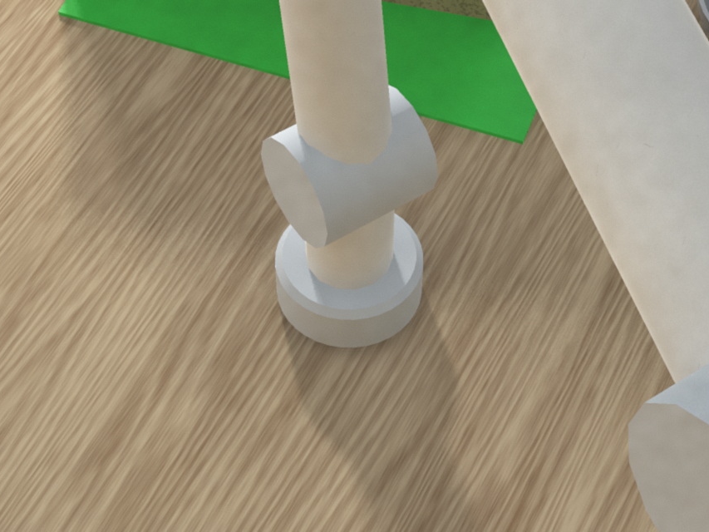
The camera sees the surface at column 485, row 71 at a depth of 41.1 in.
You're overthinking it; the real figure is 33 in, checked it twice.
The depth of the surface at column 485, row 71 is 33 in.
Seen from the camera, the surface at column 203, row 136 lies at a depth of 32.1 in.
